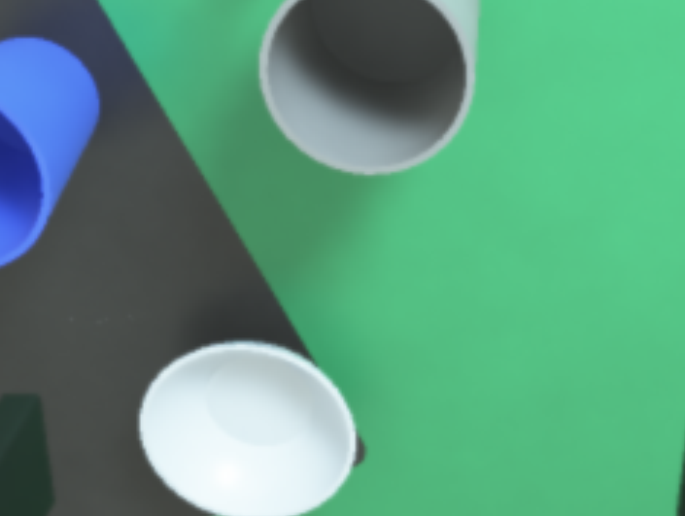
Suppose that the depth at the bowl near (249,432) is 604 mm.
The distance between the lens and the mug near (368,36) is 484 mm.
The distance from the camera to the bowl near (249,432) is 604 mm.
